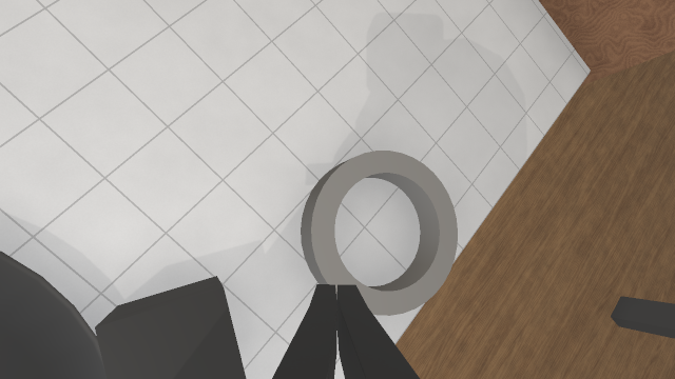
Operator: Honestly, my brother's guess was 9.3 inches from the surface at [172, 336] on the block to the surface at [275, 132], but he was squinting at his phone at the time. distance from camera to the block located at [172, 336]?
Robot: 6.7 inches
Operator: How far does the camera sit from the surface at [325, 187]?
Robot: 9.2 inches
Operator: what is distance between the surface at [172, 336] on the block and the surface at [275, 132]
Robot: 5.3 inches
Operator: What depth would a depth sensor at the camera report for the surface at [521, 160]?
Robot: 12.8 inches
